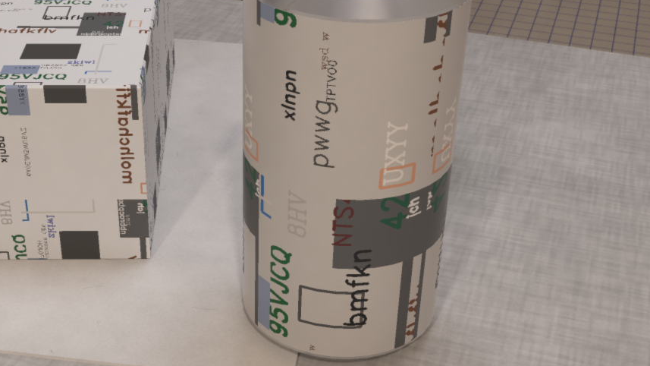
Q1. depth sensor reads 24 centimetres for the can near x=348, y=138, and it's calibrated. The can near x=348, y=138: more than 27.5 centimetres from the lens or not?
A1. no

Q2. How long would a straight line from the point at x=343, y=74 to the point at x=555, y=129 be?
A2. 19.3 centimetres

